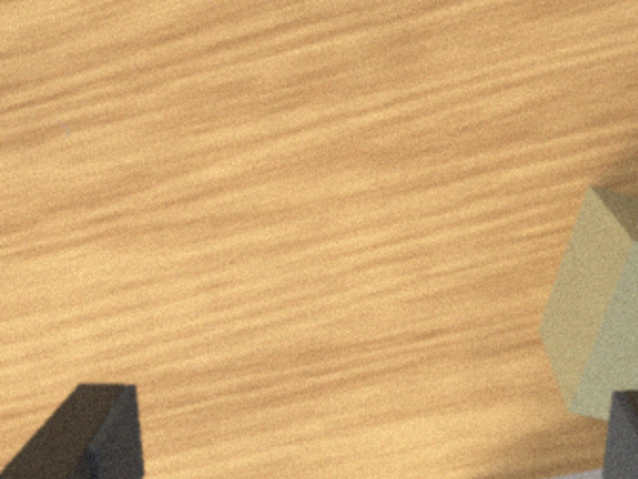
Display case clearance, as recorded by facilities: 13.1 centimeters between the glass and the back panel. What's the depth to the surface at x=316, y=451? 17.9 centimeters
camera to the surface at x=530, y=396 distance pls 17 centimeters
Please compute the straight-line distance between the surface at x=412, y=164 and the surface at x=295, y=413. 6 centimeters
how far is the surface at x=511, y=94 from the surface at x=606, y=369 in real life 5.3 centimeters
